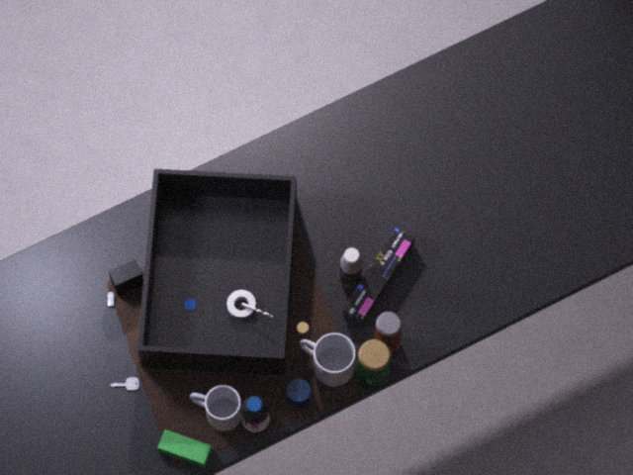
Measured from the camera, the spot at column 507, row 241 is 4.8 meters away.
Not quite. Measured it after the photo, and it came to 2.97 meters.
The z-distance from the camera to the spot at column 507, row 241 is 2.97 meters.
